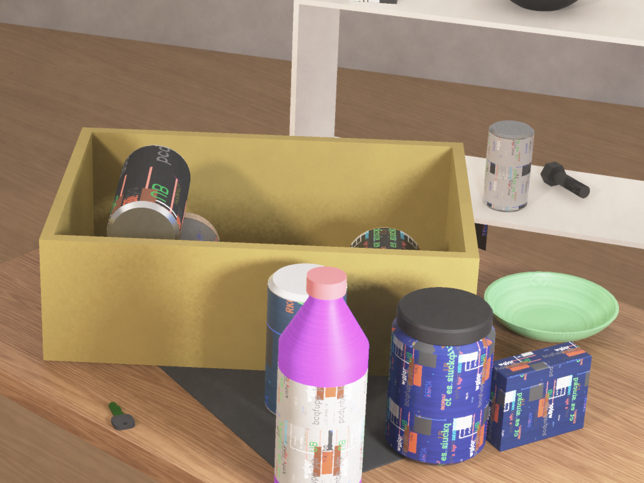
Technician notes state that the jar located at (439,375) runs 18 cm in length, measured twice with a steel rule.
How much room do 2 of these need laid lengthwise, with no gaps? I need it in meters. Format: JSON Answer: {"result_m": 0.36}
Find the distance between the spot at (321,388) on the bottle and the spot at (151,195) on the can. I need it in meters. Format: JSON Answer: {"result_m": 0.4}
